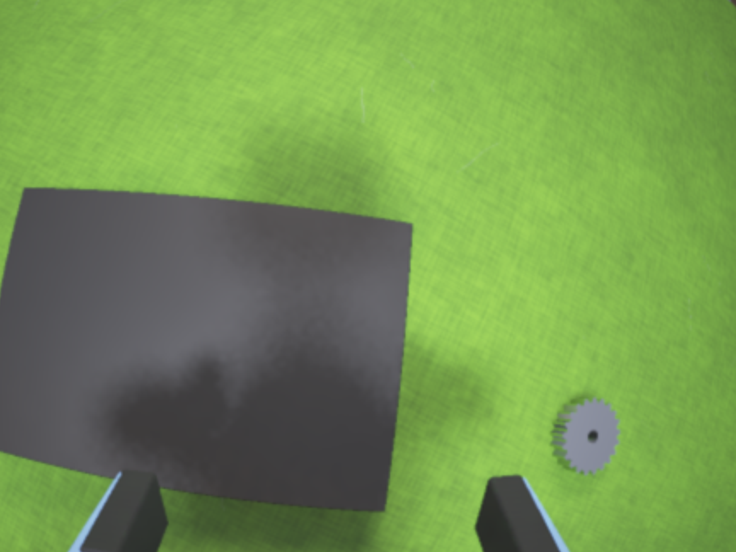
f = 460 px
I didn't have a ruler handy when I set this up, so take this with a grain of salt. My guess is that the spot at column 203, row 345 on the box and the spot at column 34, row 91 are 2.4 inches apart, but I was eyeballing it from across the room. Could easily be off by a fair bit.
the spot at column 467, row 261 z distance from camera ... 9.7 inches
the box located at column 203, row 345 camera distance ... 7.4 inches
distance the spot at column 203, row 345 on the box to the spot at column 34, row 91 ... 8.3 inches
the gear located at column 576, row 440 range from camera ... 8.8 inches
